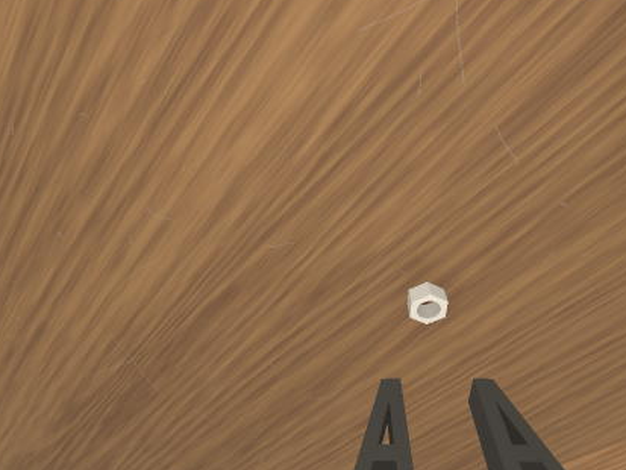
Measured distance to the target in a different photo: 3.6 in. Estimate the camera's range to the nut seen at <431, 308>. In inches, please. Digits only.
6.9
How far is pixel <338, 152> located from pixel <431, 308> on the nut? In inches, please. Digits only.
3.4
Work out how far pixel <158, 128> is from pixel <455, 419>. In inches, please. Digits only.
8.8
